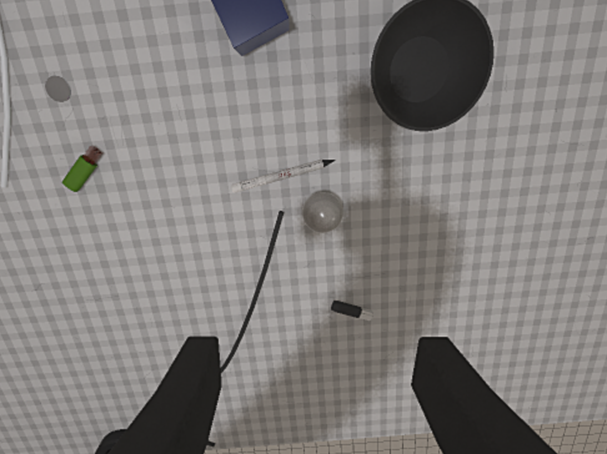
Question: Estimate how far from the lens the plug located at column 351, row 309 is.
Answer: Somewhere near 42.2 cm.

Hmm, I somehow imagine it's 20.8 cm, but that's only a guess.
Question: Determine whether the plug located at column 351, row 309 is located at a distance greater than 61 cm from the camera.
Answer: No

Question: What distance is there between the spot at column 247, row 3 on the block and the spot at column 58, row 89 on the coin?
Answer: Looks like 20.5 cm.

